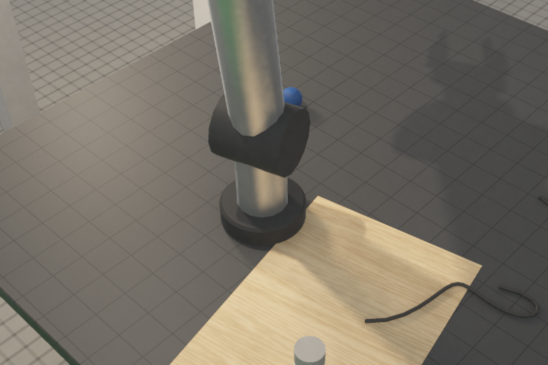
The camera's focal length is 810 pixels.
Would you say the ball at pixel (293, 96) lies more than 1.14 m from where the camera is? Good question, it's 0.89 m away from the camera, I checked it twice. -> No
